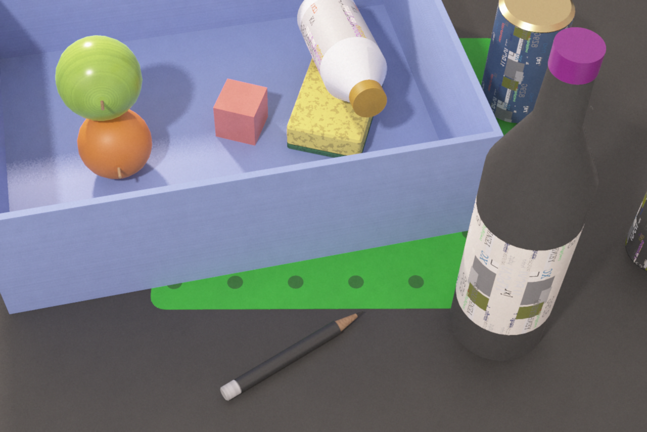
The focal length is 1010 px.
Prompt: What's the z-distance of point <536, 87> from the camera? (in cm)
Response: 91.2 cm

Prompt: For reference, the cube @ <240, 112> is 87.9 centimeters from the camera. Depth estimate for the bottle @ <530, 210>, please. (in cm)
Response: 63.6 cm

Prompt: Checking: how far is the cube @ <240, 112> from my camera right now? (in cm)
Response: 87.9 cm

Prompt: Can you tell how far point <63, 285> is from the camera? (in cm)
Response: 78.4 cm

